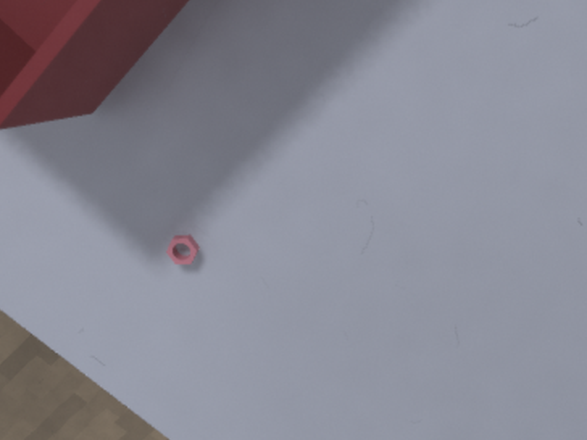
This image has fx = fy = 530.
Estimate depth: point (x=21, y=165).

195 millimetres or so.

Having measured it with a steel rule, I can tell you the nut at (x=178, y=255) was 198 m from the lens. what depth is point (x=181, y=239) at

The camera is 193 millimetres from point (x=181, y=239).

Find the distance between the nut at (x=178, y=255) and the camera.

198 m can't be right. It looks like about 198 millimetres.

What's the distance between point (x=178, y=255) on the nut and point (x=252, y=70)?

The distance is about 70 millimetres.

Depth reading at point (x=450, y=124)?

183 millimetres from the camera.

